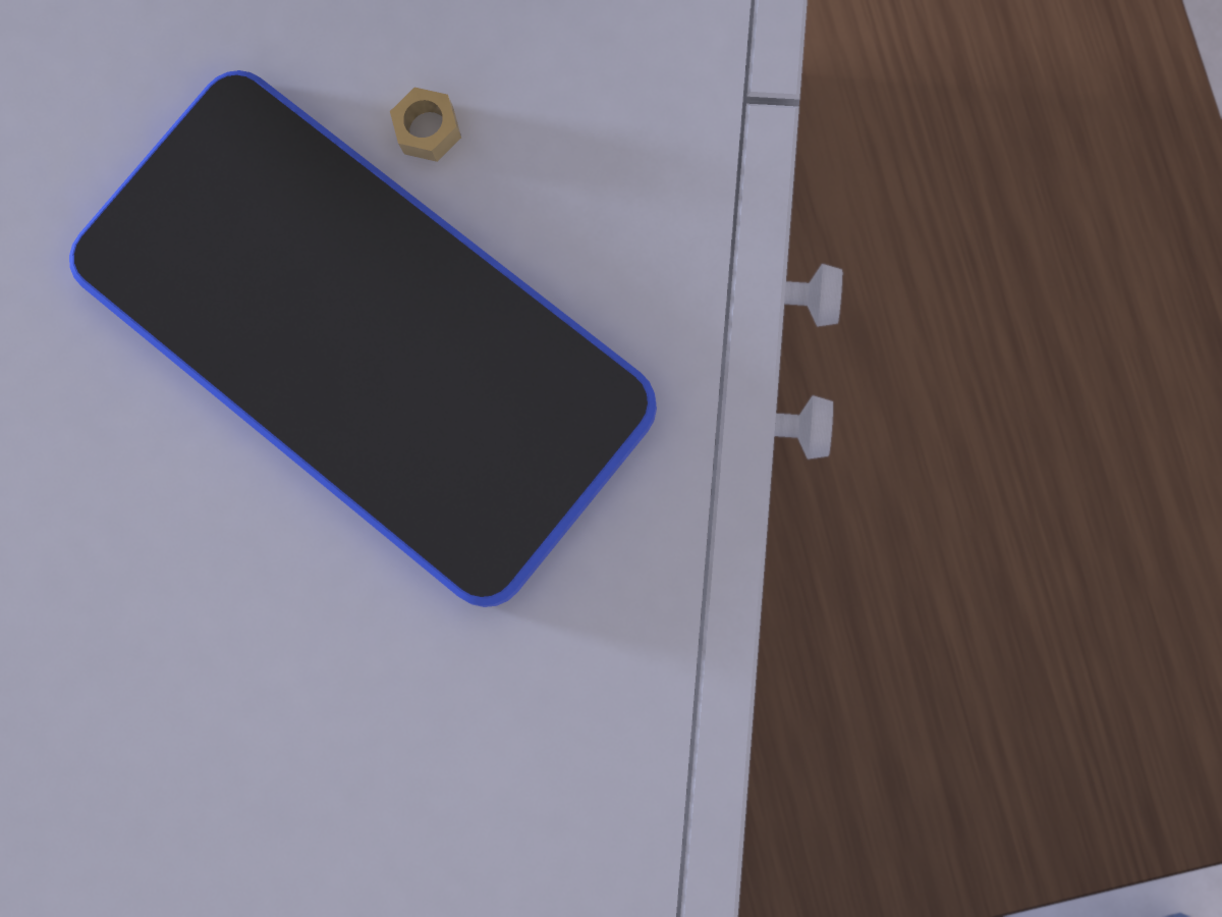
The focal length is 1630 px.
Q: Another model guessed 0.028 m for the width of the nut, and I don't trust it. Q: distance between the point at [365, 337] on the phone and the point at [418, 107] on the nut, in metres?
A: 0.065 m.
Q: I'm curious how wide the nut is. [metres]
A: 0.016 m.
